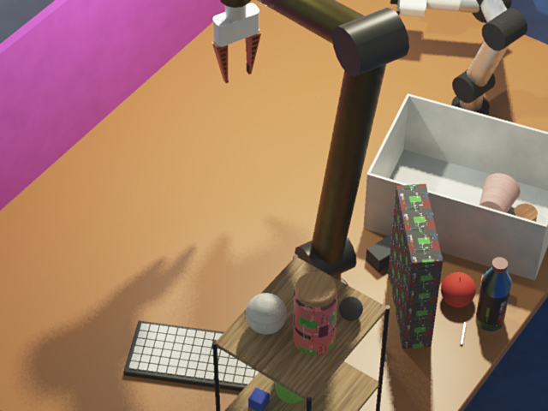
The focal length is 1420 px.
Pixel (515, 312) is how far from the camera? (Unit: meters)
roughly 2.91 metres
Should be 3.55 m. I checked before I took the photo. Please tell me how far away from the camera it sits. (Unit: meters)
3.55 metres
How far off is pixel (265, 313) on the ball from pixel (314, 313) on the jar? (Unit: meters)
roughly 0.12 metres
